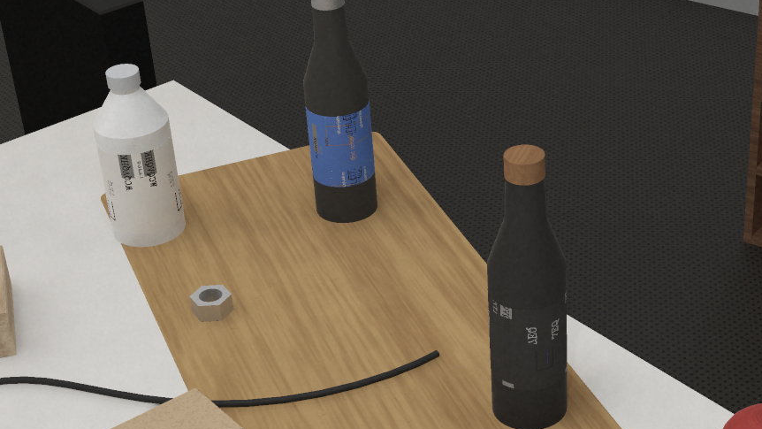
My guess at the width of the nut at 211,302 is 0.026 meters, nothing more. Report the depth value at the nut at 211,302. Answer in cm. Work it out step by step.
True span ~ 3.5 cm
Edge pixels: (191, 304), (232, 302)
Span in the image = sqrt((232 - 191)**2 + (304 - 302)**2) = 41 px
Focal length ~ 1570 px
Distance = focal length * true span / span in the image = 1570 * 3.5 / 41 = 134.0 cm
